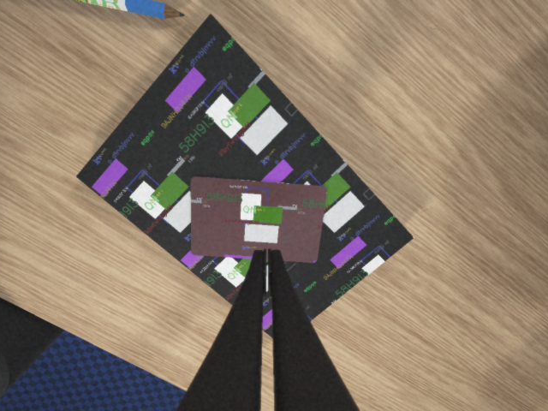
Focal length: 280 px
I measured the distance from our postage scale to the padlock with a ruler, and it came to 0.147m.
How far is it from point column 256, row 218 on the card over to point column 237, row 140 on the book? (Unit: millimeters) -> 51 mm
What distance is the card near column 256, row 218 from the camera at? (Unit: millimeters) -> 181 mm
